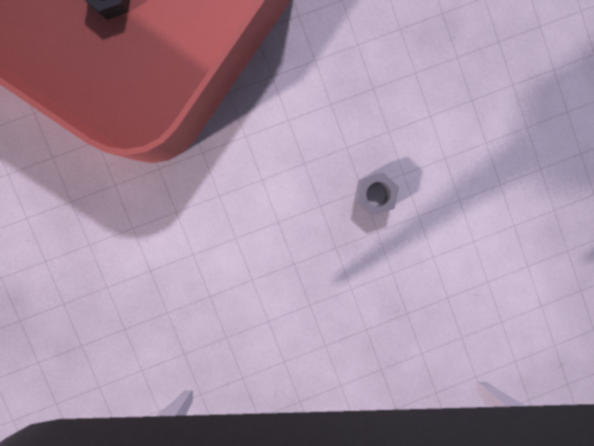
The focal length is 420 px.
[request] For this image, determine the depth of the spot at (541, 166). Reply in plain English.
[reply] 0.189 m.
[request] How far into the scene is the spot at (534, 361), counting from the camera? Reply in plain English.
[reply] Somewhere near 0.194 m.
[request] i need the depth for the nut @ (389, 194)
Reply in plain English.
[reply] About 0.18 m.
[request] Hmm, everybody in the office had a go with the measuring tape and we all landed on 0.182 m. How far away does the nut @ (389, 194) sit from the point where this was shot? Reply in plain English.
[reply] Based on your figure, 0.182 m.
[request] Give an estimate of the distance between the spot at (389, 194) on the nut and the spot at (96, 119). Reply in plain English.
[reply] It comes to 0.127 m.
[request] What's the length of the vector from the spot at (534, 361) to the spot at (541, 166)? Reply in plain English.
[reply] It comes to 0.09 m.
